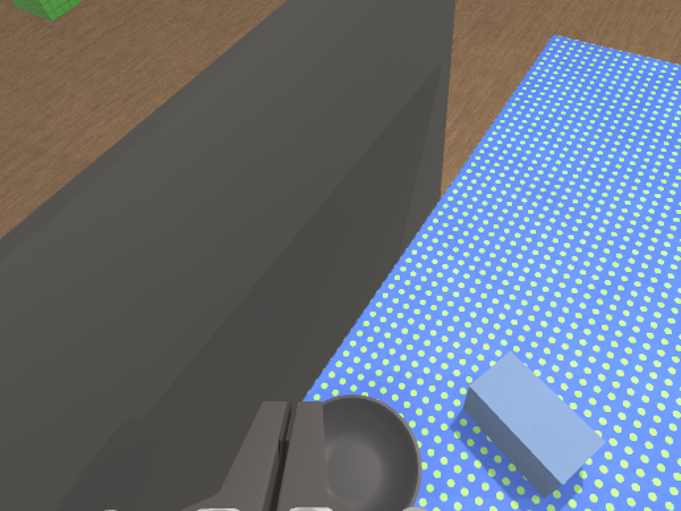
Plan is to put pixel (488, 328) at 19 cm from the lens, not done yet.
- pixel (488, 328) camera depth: 52.5 cm.
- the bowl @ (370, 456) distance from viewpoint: 46.4 cm.
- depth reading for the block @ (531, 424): 40.5 cm.
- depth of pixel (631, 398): 46.9 cm.
